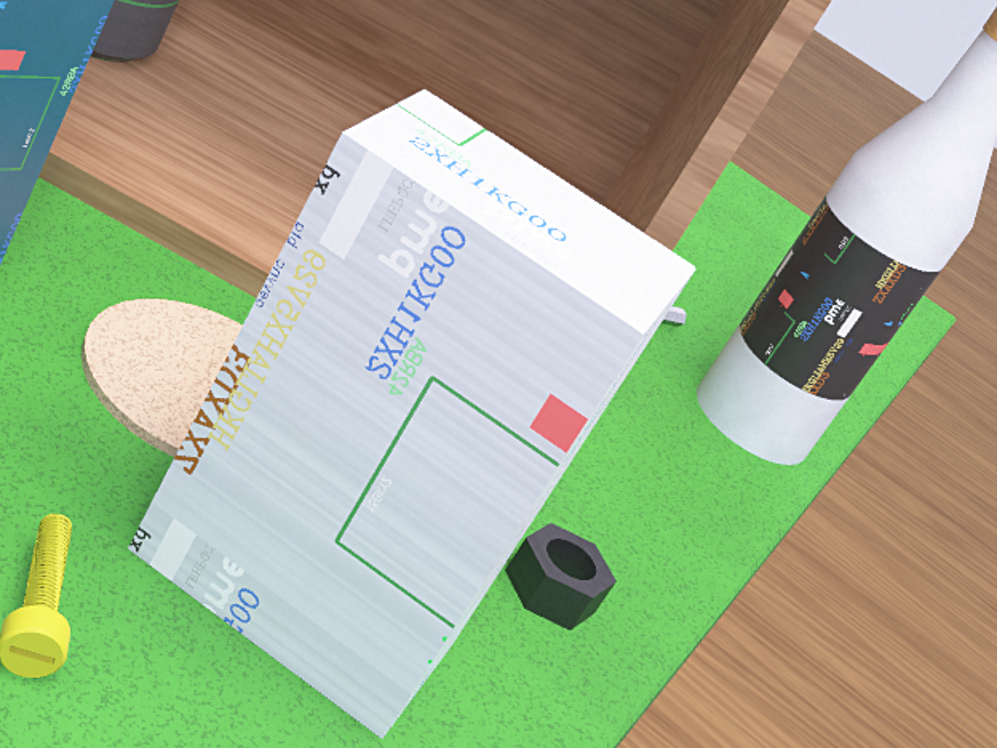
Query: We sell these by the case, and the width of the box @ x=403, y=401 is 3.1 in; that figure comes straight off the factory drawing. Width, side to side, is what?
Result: 3.1 in.
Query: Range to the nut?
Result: 18.6 in.
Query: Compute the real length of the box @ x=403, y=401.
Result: 5.3 in.
